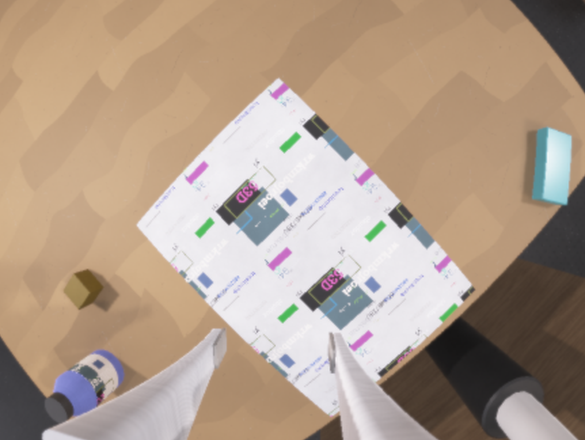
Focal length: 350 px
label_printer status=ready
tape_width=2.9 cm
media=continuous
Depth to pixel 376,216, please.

approx. 33.1 cm

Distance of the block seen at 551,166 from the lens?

approx. 29.5 cm

